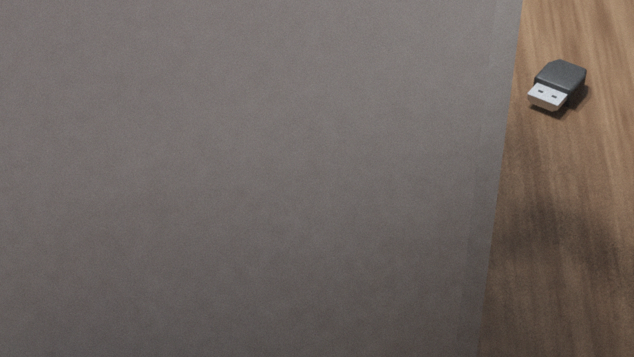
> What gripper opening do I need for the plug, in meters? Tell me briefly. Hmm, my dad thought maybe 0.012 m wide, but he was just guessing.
Close to 0.02 m.
